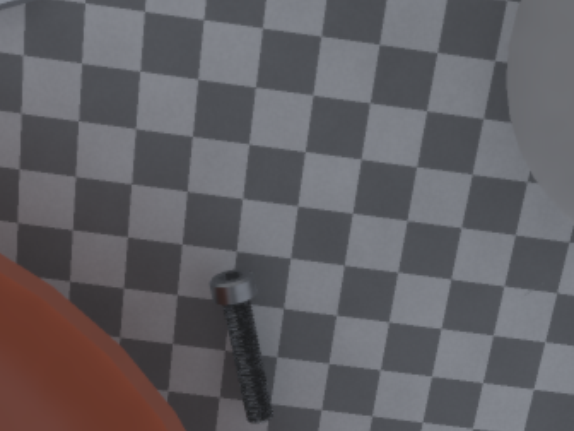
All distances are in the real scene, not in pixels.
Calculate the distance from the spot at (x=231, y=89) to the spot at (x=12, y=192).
5 cm
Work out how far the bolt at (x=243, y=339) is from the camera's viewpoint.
19.2 cm
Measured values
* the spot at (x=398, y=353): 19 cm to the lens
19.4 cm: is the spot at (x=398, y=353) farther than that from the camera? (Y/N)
N
